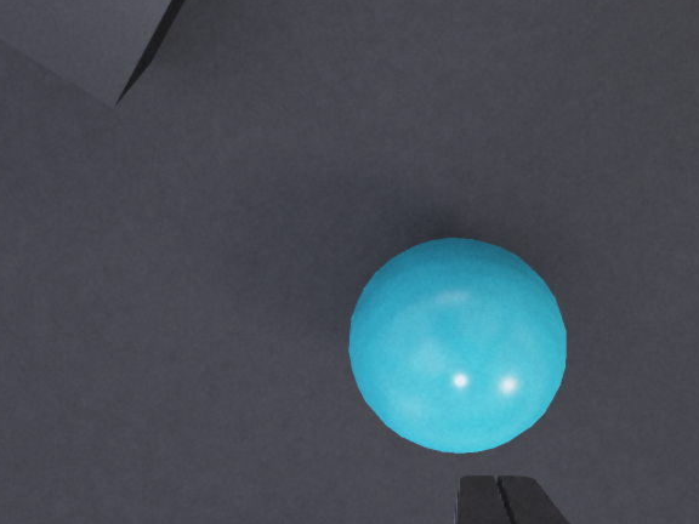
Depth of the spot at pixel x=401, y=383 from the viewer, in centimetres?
13.1
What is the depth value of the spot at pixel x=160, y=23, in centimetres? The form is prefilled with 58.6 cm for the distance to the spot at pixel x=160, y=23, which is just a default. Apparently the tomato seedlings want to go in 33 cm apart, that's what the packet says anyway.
11.6
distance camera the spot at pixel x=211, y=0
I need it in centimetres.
13.4
